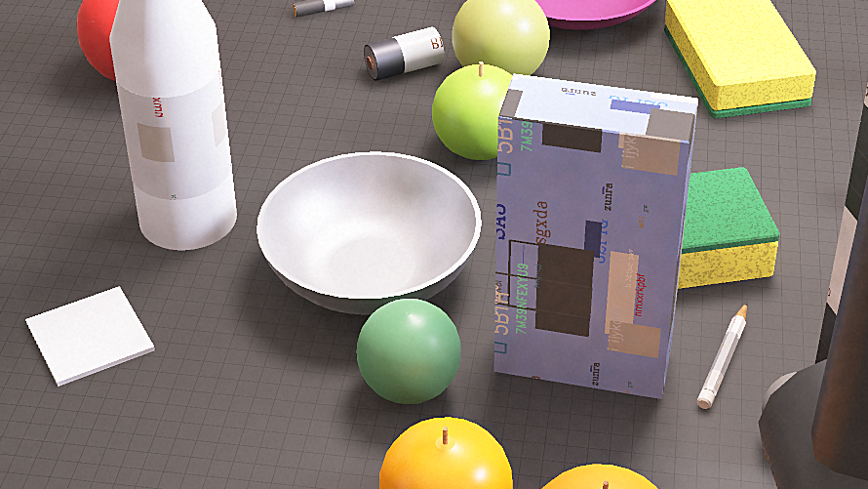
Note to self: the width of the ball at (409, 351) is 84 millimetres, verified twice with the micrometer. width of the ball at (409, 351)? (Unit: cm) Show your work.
True size: about 8.4 cm (your figure)
So the width is 8.4 cm.
